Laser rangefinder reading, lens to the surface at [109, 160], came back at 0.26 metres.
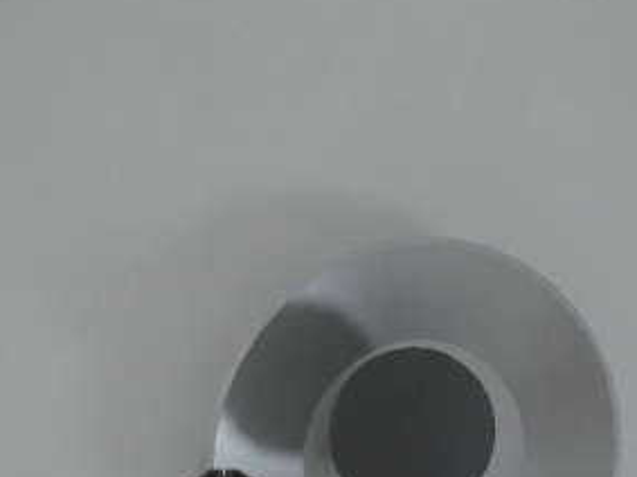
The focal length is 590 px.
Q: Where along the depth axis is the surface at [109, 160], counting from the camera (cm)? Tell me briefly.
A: It's 26 centimetres.
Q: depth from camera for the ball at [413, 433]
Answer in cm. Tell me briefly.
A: 18.2 centimetres from the camera.
